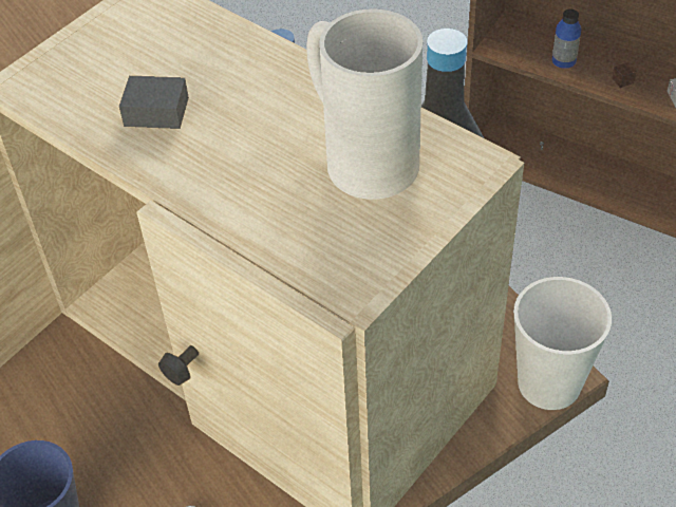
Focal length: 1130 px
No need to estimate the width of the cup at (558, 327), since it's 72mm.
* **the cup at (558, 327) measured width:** 72mm
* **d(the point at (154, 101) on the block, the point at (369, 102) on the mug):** 190mm
